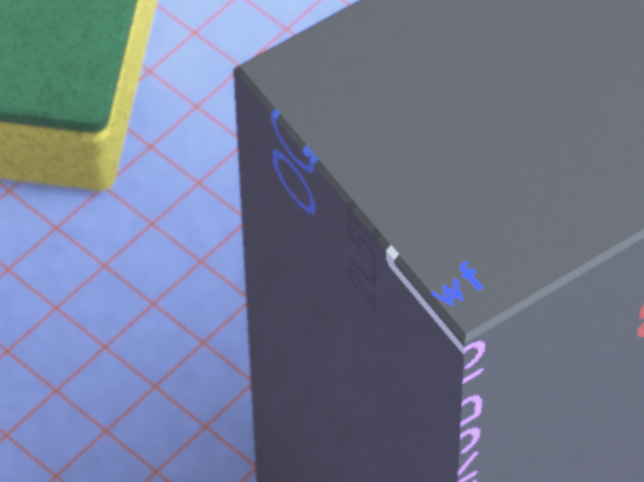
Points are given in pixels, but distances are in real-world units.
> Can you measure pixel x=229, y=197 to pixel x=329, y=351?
Roughly 22.6 centimetres
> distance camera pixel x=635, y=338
Roughly 48.9 centimetres
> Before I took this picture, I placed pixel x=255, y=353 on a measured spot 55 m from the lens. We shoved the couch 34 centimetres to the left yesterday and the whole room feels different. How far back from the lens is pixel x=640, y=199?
Roughly 46.9 centimetres
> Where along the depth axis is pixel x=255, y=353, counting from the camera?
55 m can't be right. It looks like about 54.6 centimetres.
